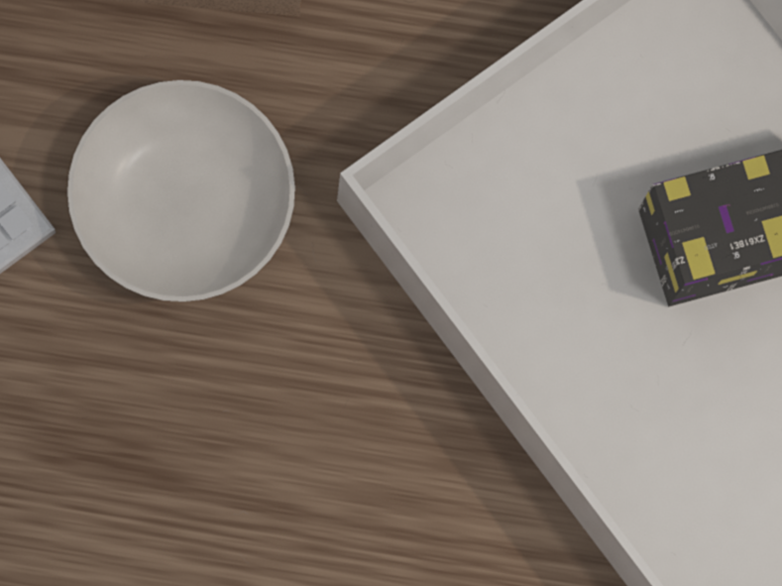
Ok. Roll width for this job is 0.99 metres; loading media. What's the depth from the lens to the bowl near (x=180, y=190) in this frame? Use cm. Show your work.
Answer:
Real span ≈ 14.1 cm
Opposite edges: (102, 269), (260, 112)
Apparent span = √((260 - 102)² + (269 - 112)²) = 223 px
Focal length ≈ 2880 px
Depth = focal length · real span / apparent span = 2880 · 14.1 / 223 = 182.1 cm
